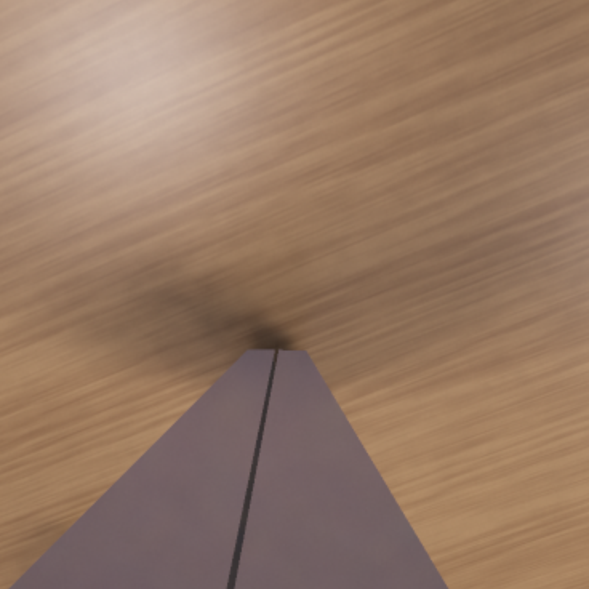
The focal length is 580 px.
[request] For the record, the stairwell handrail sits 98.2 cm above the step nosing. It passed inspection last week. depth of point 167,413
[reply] 14.9 cm
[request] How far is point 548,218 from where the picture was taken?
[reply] 12.4 cm
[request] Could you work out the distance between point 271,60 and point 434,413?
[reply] 9.5 cm
